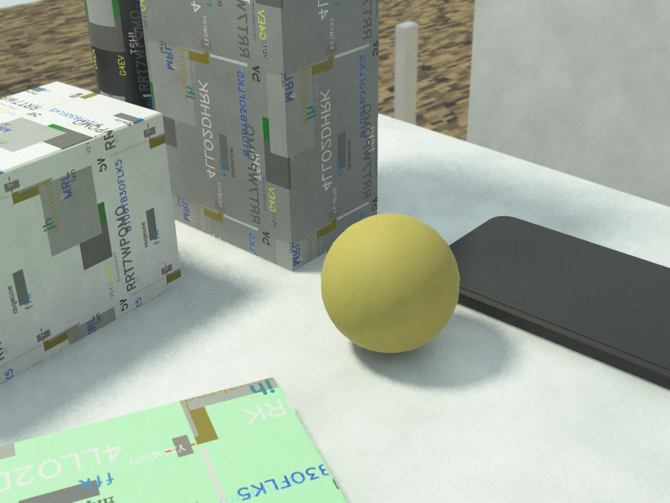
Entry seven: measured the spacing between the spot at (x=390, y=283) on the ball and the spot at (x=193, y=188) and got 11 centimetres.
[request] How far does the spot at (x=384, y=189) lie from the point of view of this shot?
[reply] 35 centimetres
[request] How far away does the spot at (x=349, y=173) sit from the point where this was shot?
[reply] 30 centimetres
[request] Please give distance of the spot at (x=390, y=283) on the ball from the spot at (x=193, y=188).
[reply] 11 centimetres
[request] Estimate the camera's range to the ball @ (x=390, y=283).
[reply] 23 centimetres
